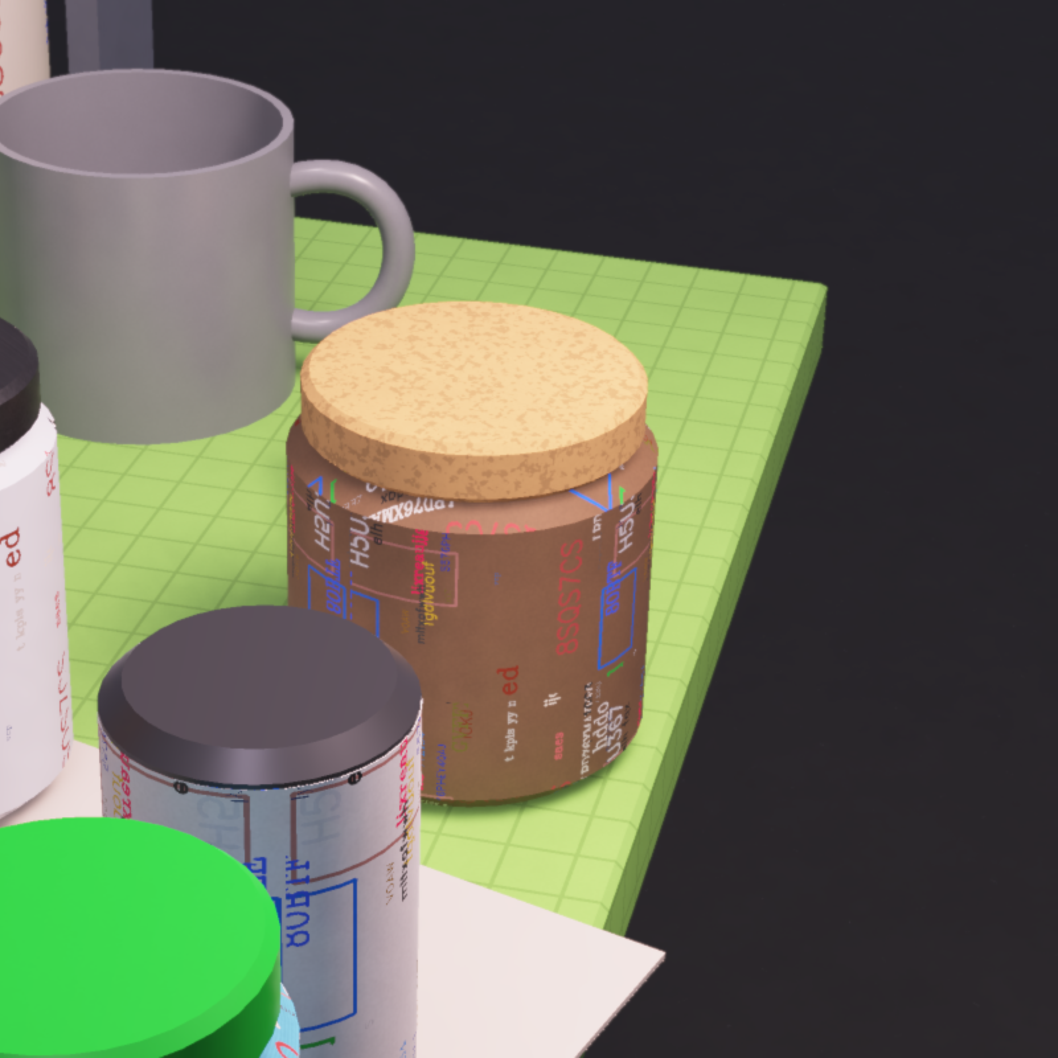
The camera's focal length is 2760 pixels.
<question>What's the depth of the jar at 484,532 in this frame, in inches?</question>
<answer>Approx. 24.4 inches.</answer>
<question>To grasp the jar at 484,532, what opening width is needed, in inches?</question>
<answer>Approx. 3.4 inches.</answer>
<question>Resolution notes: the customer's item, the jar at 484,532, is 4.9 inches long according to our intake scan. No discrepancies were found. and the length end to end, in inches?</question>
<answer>4.9 inches.</answer>
